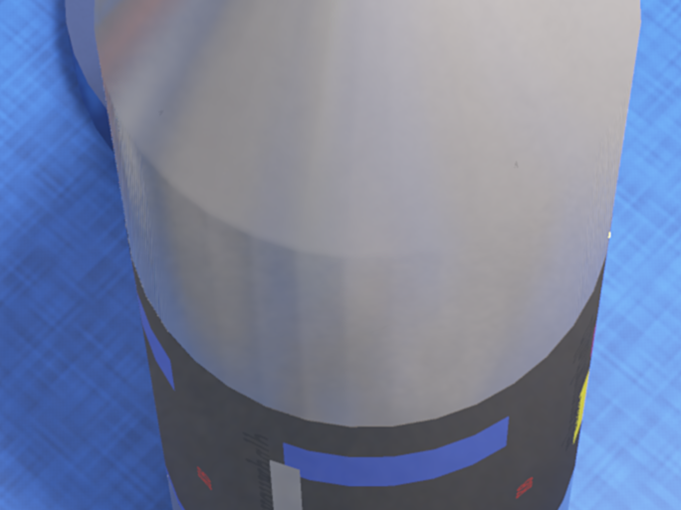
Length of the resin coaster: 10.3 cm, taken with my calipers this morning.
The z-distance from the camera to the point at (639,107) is 82.5 cm.
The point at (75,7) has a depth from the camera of 80.9 cm.
